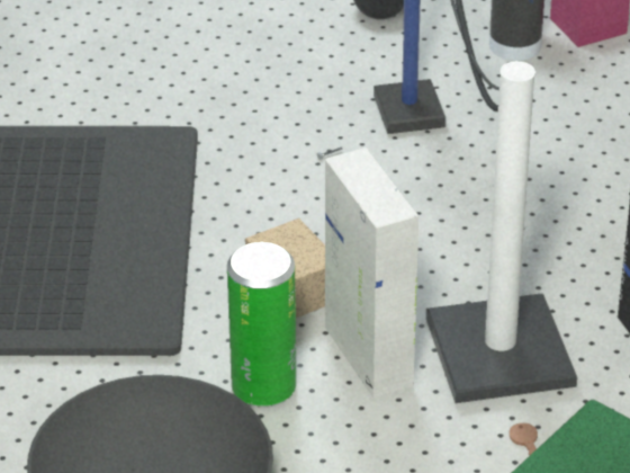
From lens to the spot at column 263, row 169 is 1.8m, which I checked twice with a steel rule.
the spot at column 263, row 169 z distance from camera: 1.8m
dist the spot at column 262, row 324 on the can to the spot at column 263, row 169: 0.28m
